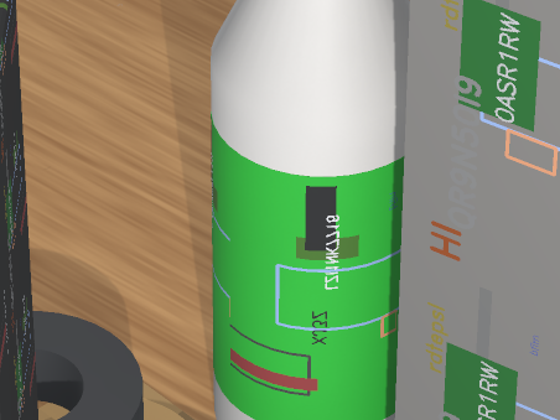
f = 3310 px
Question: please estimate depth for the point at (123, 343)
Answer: 90.4 cm

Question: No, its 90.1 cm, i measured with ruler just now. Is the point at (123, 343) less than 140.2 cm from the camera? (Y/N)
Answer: Y

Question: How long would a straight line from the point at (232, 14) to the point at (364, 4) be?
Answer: 3.8 cm

